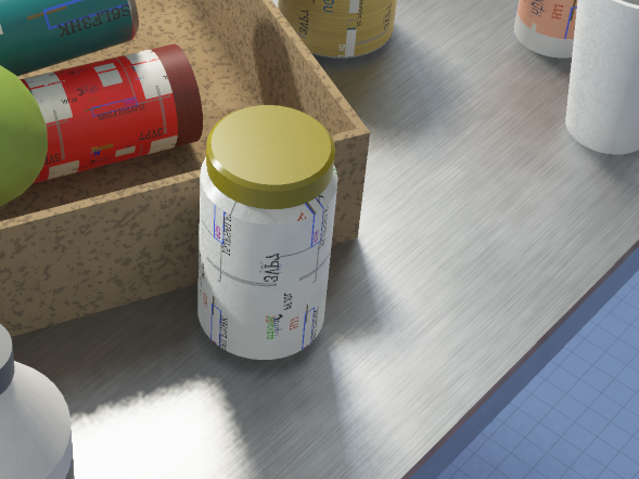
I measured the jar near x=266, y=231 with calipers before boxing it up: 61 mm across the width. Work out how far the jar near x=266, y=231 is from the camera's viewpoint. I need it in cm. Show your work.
Actual size = 6.1 cm (given)
Edges: (200, 231), (332, 233)
Size in pixels = sqrt((332 - 200)**2 + (233 - 231)**2) = 132 px
Focal length ~ 1430 px
Depth = focal length * actual size / size in pixels = 1430 * 6.1 / 132 = 66.1 cm
